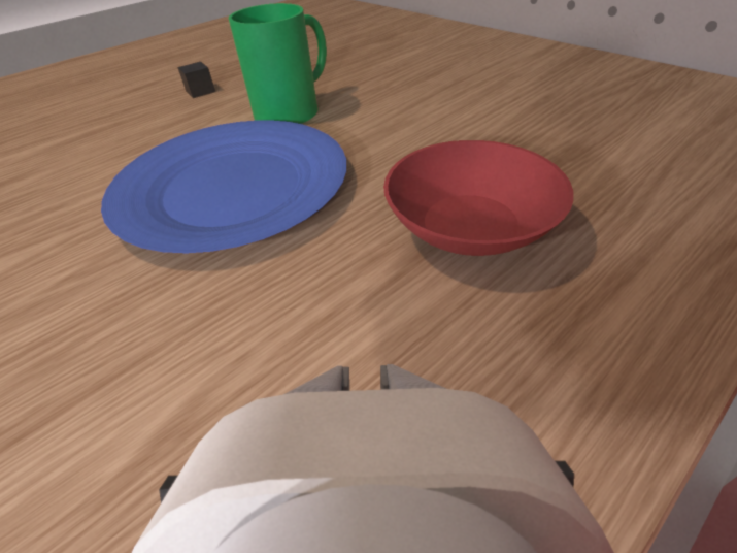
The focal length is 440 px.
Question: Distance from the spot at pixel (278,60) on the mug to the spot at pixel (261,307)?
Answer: Roughly 26.7 cm.

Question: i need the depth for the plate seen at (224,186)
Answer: Around 38.1 cm.

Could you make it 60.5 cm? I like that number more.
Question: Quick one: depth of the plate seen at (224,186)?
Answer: Approximately 38.1 cm.

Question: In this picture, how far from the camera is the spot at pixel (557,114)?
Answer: The spot at pixel (557,114) sits about 44.8 cm away.

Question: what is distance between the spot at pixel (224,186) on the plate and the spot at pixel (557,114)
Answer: Just about 33.8 cm.

